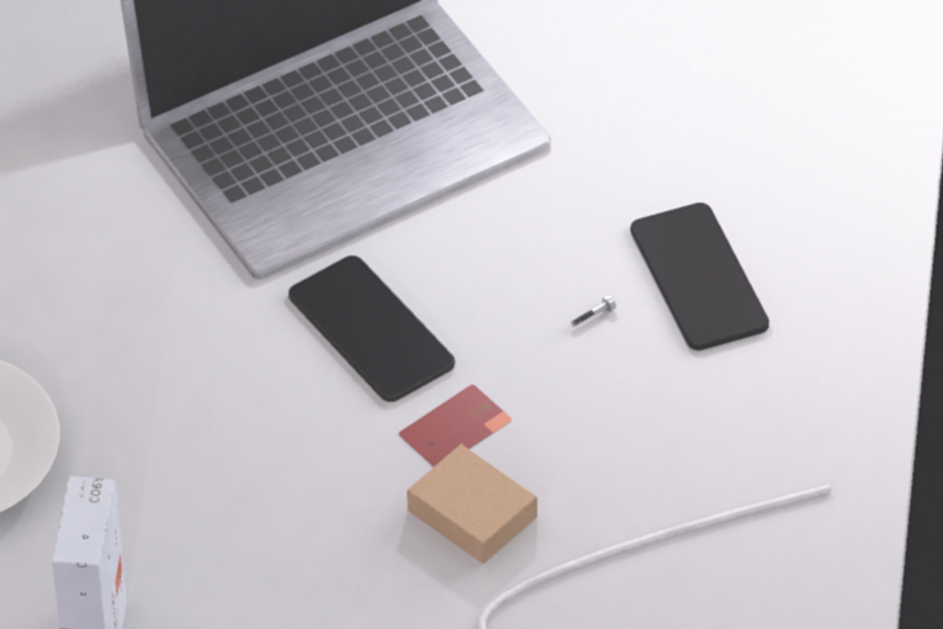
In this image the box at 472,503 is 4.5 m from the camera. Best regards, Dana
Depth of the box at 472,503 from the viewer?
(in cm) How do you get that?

Distance ≈ 450.0 cm (given)
There's nothing to calculate: the depth is 450.0 cm.
